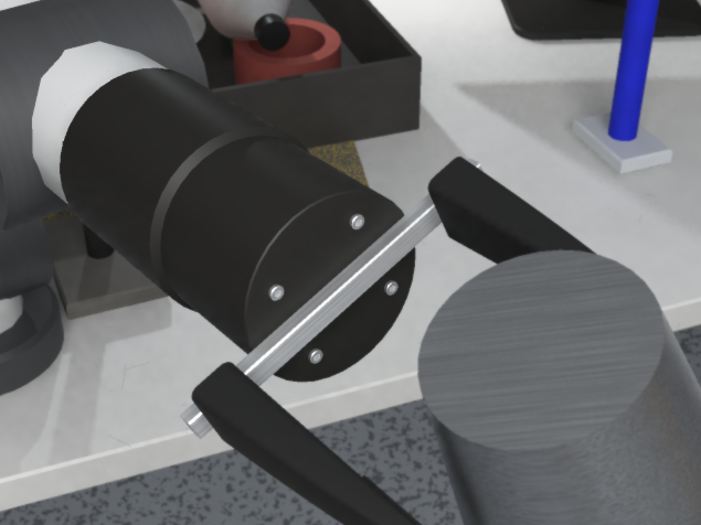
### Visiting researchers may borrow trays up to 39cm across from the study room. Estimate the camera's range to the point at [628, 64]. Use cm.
102.1 cm, roughly.

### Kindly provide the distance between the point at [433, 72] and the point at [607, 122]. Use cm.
Looks like 20.5 cm.

